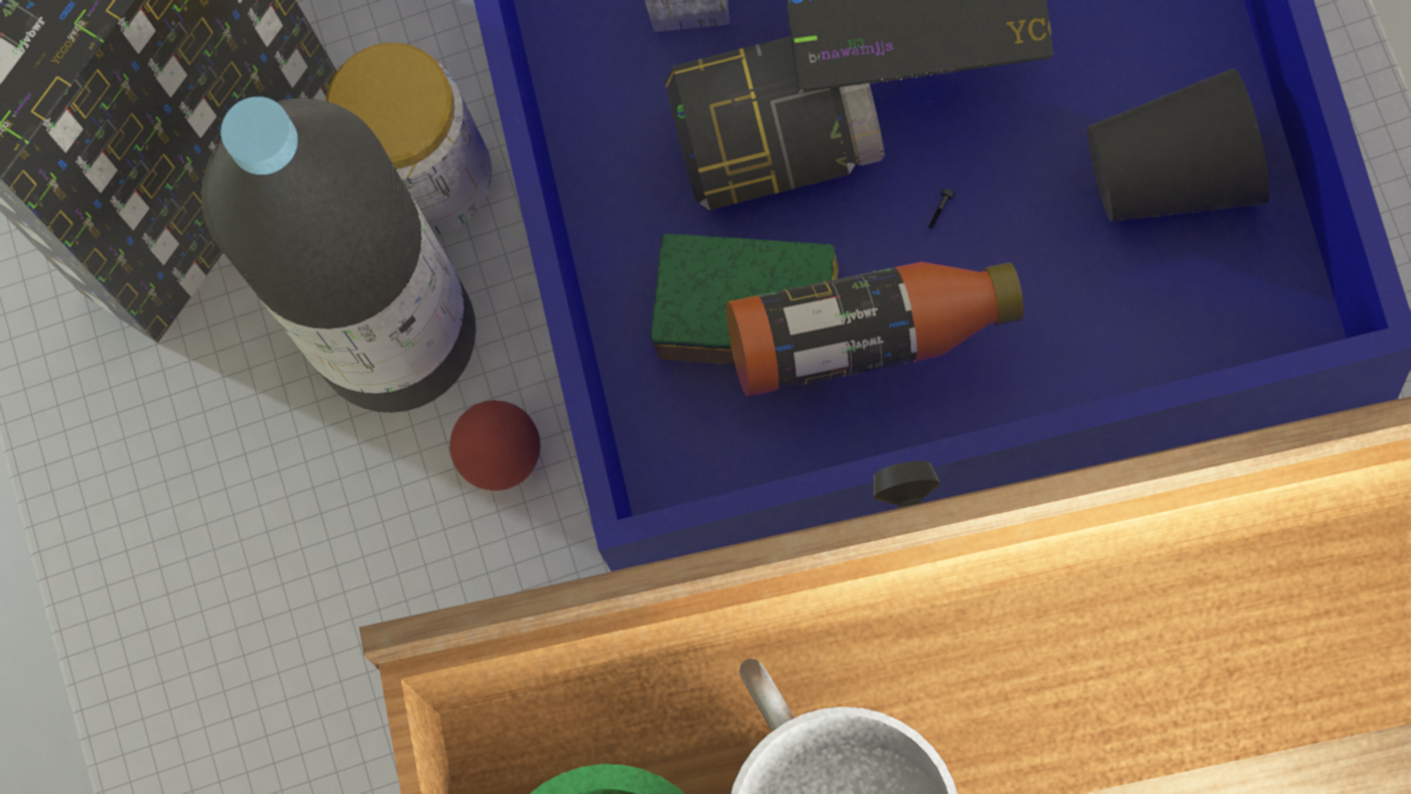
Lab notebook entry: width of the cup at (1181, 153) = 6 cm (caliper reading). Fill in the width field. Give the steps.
Actual size = 6.0 cm (your figure)
No estimate is needed, so the answer is 6.0 cm.
